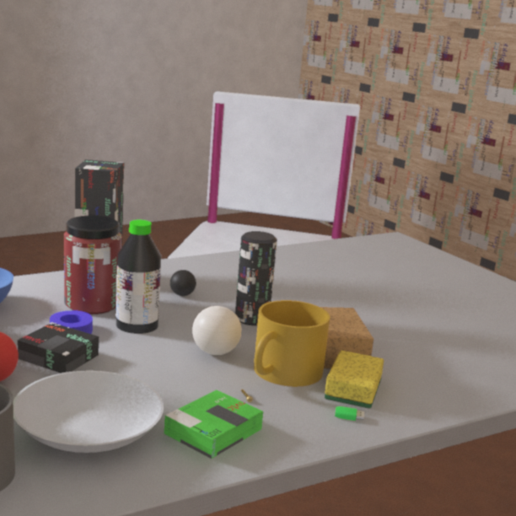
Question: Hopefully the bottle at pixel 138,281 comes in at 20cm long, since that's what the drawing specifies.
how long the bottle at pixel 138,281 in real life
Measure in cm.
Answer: 16.2

